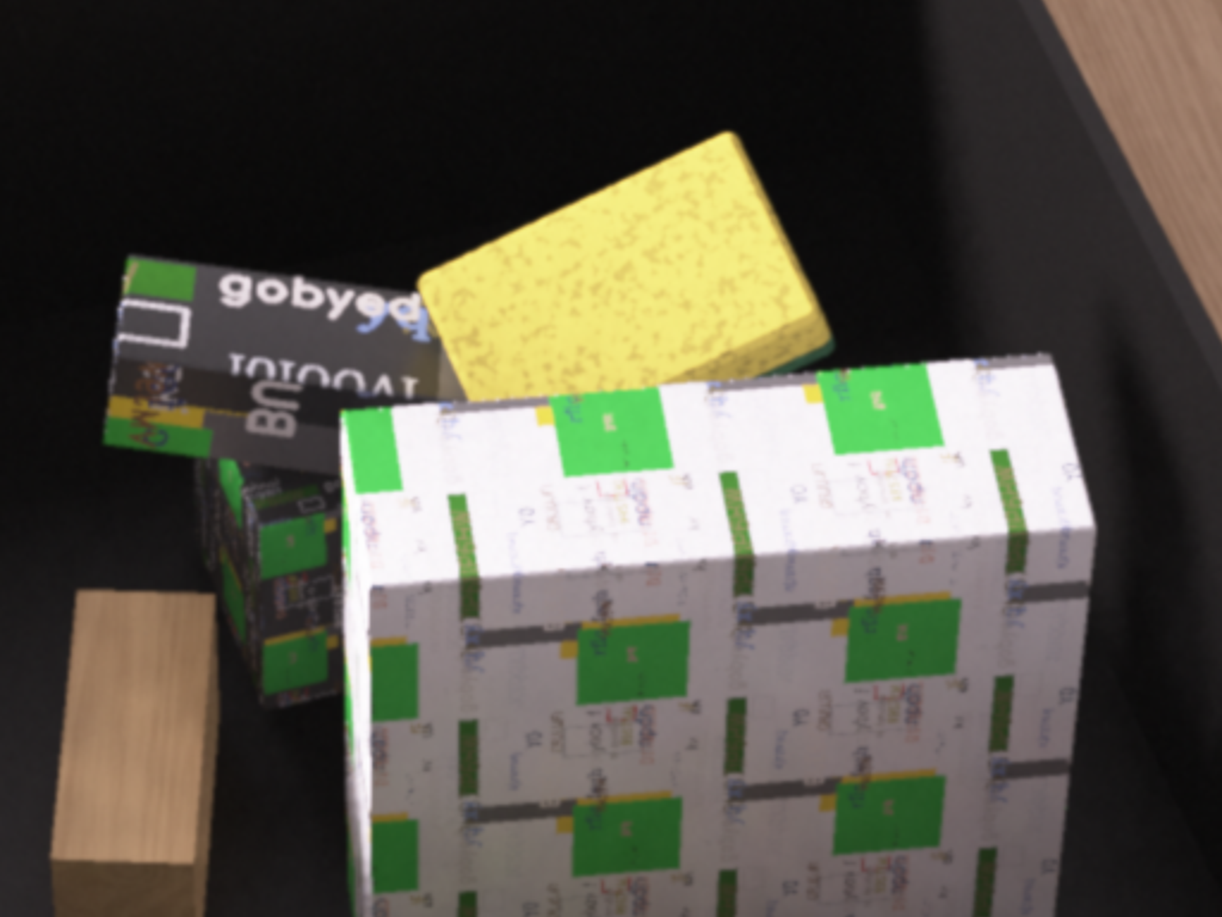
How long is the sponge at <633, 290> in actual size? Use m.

0.1

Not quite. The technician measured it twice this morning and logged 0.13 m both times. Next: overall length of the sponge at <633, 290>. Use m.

0.13

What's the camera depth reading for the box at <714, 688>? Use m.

2.27

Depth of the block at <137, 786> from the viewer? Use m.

2.41

